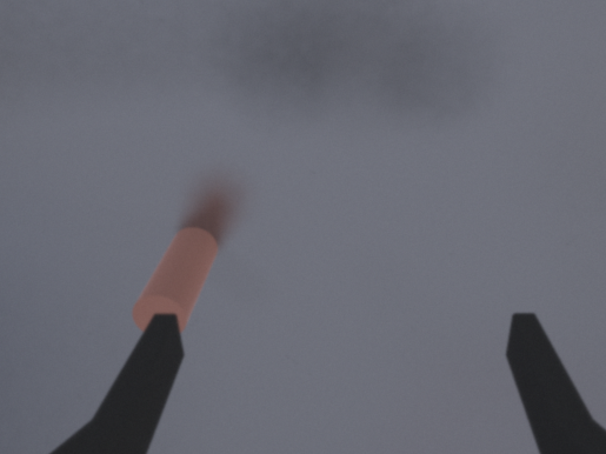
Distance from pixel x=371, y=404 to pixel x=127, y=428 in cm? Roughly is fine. 18 centimetres
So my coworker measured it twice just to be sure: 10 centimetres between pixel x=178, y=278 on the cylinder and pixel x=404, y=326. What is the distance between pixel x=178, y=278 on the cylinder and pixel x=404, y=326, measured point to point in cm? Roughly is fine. 10 centimetres
